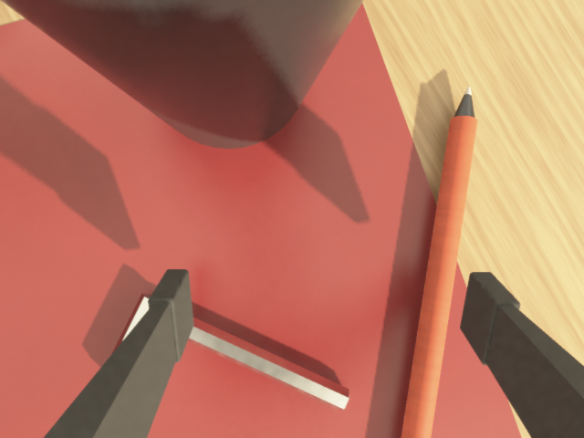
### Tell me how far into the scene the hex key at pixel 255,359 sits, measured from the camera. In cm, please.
12.8 centimeters

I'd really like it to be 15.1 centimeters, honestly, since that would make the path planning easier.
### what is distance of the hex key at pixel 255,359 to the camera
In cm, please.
12.8 centimeters

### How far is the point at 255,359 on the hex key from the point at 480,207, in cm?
9.4 centimeters

